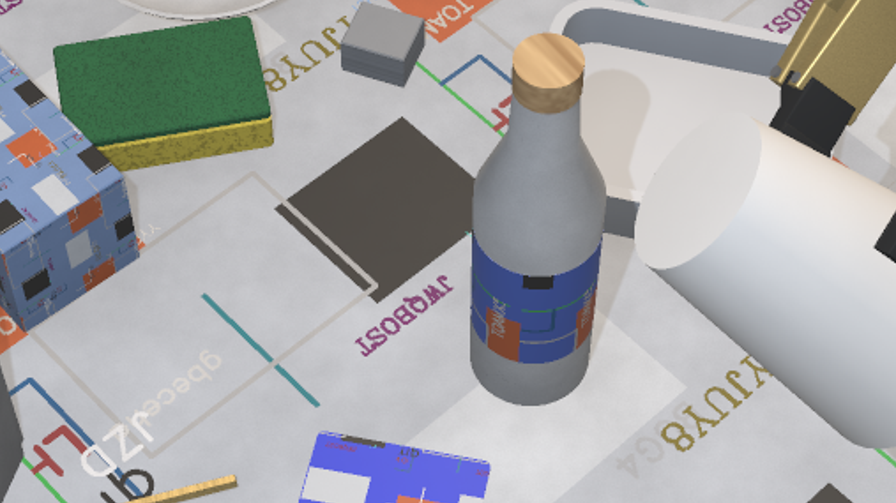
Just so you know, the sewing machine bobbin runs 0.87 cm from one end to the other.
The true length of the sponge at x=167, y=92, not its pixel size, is 10.6 cm.
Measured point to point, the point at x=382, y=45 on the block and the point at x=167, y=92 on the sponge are 11.9 cm apart.
